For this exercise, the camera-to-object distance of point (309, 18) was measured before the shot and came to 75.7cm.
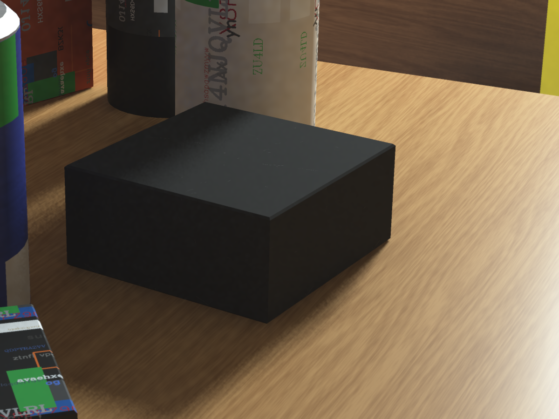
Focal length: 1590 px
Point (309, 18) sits 75.7cm from the camera.
